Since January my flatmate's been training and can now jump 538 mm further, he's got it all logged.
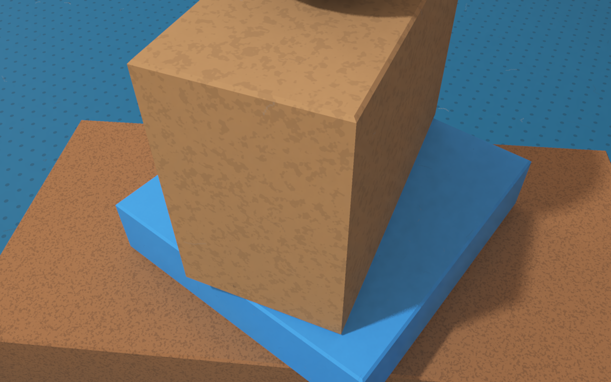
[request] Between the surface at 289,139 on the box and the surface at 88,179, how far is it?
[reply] 150 mm
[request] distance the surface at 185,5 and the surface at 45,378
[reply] 354 mm
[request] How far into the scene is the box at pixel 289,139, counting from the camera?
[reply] 110 mm
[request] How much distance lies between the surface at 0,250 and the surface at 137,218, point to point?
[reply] 151 mm
